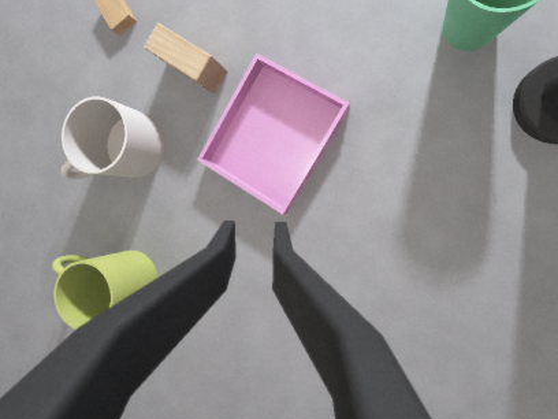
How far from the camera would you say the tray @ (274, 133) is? Around 16.9 inches.
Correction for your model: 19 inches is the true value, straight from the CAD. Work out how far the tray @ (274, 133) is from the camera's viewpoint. You said it's 19 inches.
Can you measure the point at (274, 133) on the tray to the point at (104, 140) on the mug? 10.7 inches
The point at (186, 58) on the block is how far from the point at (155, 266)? Straight line: 12.2 inches.
